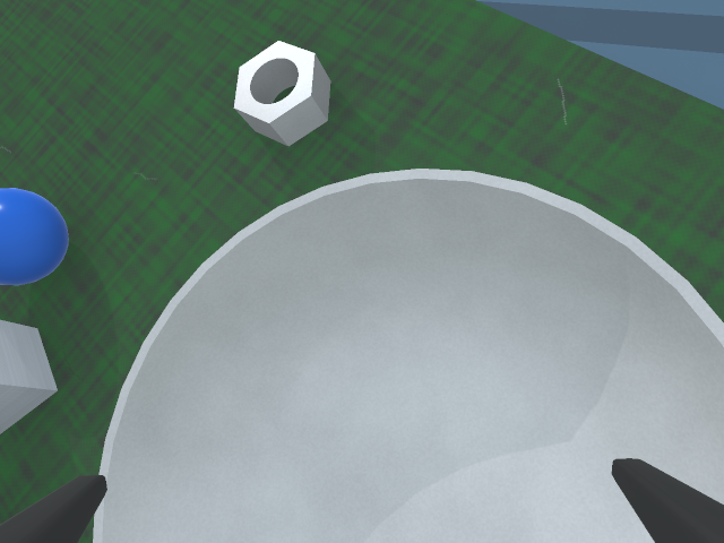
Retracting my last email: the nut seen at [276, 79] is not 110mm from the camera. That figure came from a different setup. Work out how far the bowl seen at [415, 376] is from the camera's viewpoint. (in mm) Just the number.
164
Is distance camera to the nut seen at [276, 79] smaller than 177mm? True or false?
false
